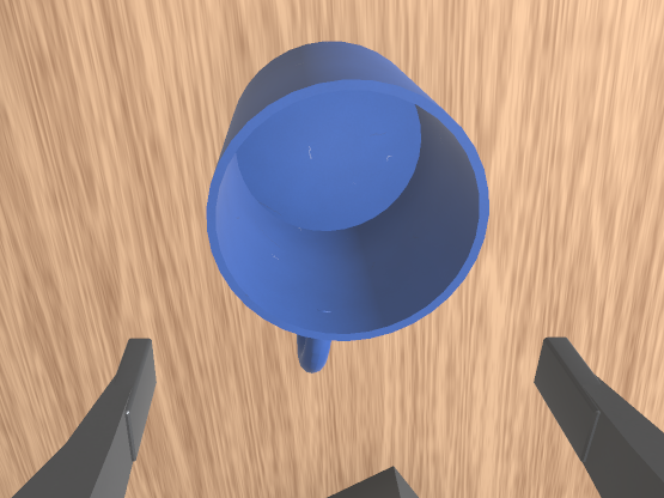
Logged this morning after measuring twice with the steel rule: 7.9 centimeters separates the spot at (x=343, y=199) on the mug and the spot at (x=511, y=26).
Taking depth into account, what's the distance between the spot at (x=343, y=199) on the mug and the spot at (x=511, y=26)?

No need to estimate: it's 7.9 centimeters.

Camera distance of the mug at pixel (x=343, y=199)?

The depth is 22.8 centimeters.

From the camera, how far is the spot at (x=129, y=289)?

24.1 centimeters from the camera.

